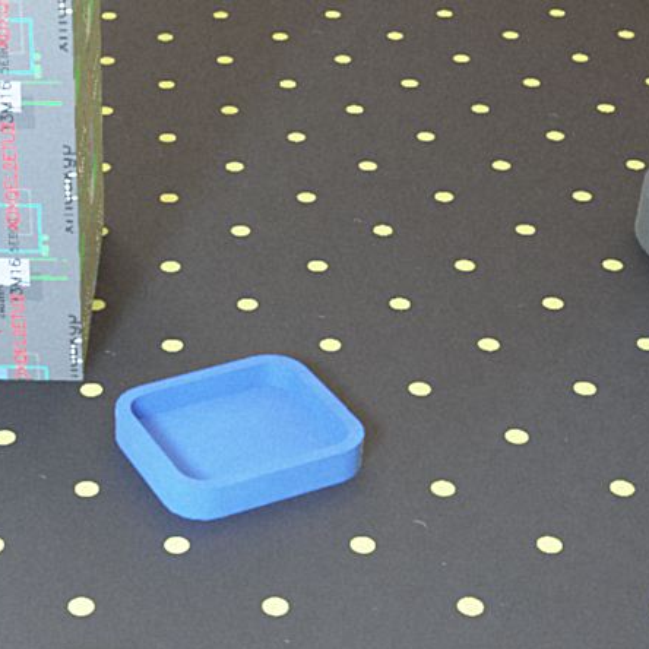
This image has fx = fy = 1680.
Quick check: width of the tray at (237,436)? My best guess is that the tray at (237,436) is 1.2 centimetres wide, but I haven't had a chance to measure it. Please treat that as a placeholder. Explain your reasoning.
Depth ≈ 75.8 cm
Edges: (133, 463), (345, 408)
Size in the image = √((345 - 133)² + (463 - 408)²) = 219 px
Physical size = depth × size in the image / focal length = 75.8 × 219 / 1680 = 9.9 cm
